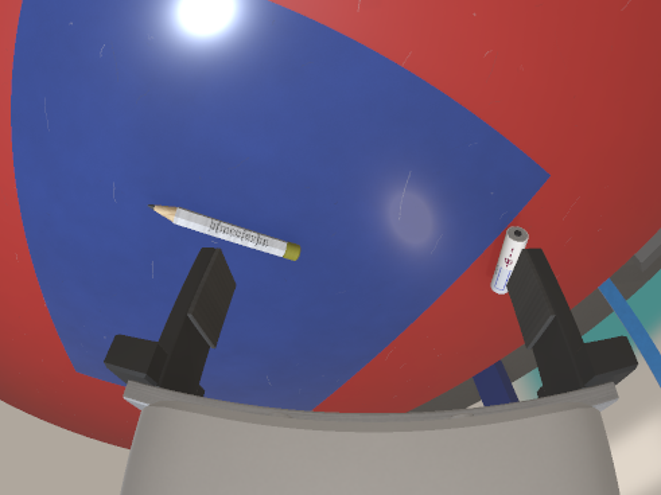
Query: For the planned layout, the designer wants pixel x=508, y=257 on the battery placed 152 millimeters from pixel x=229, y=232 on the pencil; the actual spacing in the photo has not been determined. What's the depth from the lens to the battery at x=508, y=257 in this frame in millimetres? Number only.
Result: 220
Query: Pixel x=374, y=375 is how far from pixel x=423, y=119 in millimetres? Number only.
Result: 319
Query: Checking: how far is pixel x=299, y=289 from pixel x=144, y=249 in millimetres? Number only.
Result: 117
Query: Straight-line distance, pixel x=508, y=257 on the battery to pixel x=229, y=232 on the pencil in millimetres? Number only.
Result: 202
